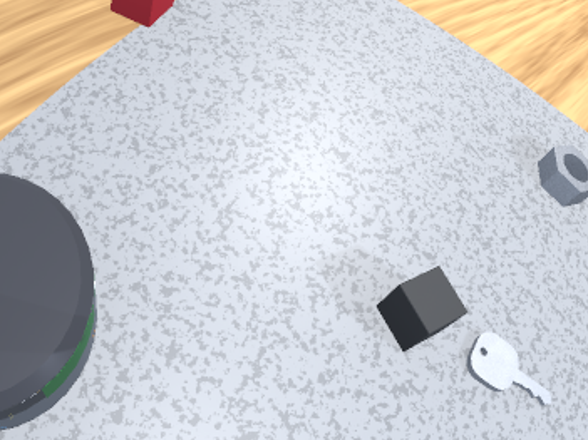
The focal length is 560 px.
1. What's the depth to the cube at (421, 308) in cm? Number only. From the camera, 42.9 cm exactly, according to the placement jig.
42.9
